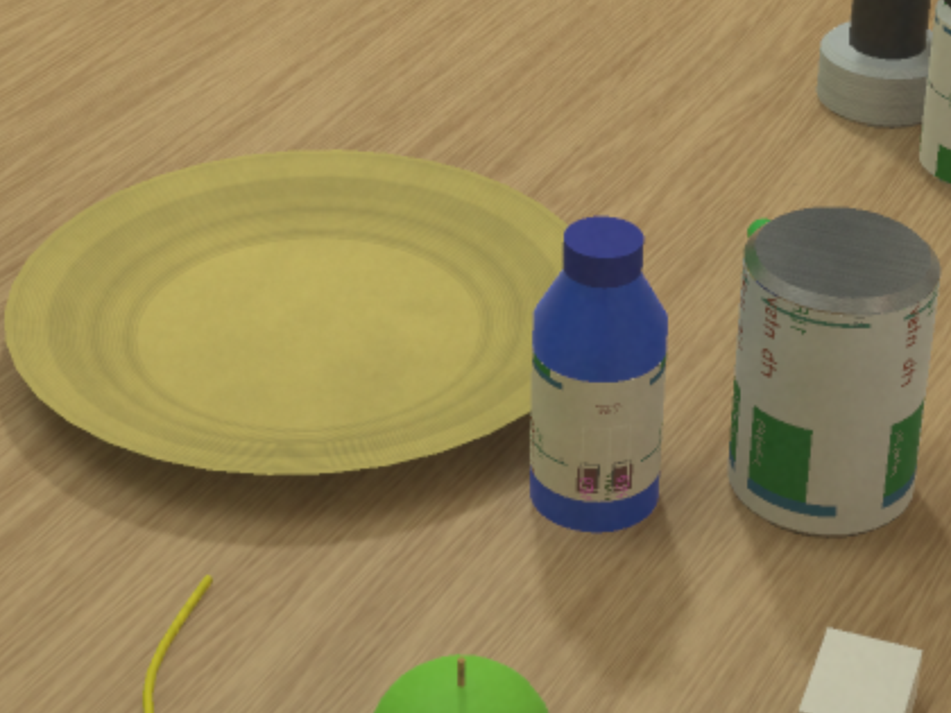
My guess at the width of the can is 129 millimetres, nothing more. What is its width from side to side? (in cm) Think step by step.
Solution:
Distance ~ 81.6 cm
Opposite edges: (737, 365), (927, 379)
Apparent size = sqrt((927 - 737)**2 + (379 - 365)**2) = 191 px
Focal length ~ 2160 px
Real size = distance * apparent size / focal length = 81.6 * 191 / 2160 = 7.2 cm
